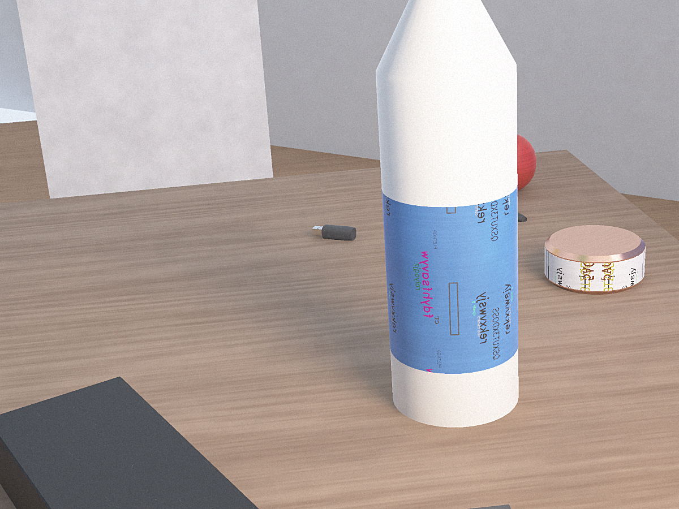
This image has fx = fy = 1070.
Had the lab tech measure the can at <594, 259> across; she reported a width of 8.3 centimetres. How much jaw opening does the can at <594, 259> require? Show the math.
Physical size ~ 8.3 cm (given)
So the width is 8.3 cm.
